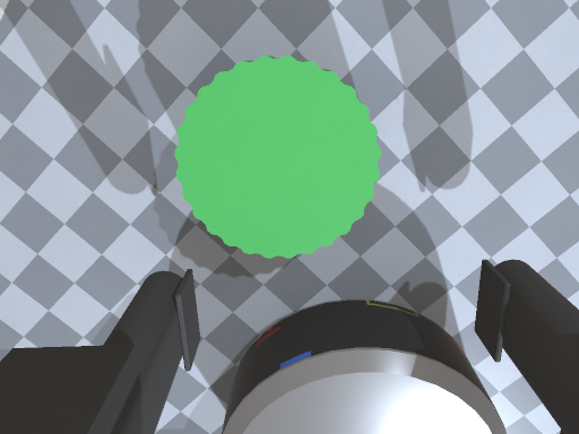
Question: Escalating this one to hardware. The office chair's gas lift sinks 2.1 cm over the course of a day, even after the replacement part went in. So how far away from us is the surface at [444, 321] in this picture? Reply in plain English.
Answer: The surface at [444, 321] is at a depth of 15.3 cm.

